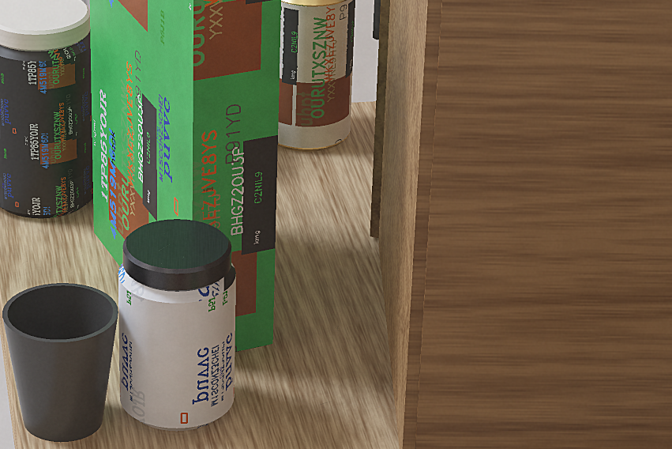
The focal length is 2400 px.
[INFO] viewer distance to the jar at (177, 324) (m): 1.39
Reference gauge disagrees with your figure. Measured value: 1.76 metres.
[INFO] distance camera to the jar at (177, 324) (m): 1.76
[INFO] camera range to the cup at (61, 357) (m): 1.75
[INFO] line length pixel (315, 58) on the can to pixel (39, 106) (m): 0.28
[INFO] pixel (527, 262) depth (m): 1.69
